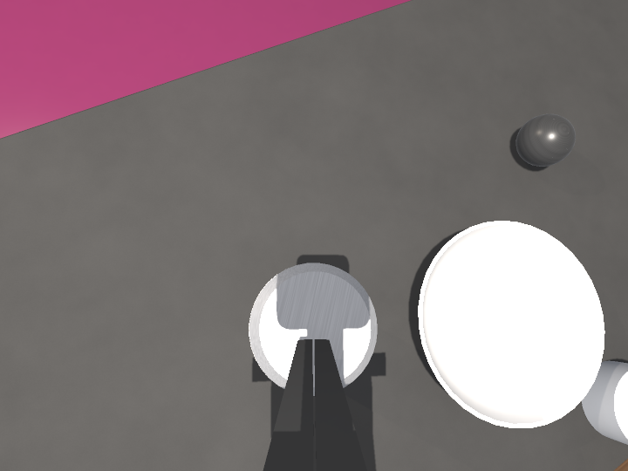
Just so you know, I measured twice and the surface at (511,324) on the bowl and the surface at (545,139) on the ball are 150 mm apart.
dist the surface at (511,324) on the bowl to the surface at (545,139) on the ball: 150 mm.
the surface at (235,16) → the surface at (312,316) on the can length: 1279 mm.
